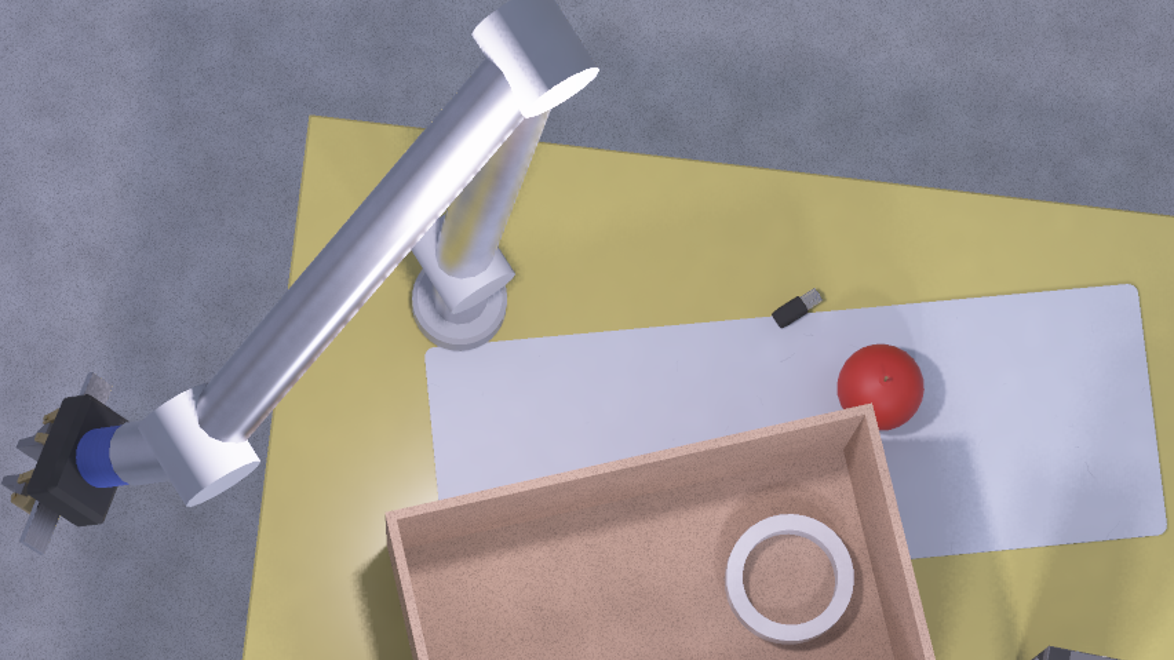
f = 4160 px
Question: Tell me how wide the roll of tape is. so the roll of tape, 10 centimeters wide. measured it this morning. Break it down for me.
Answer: Physical size = 10.0 cm (as stated)
There's nothing to calculate: the width is 10.0 cm.
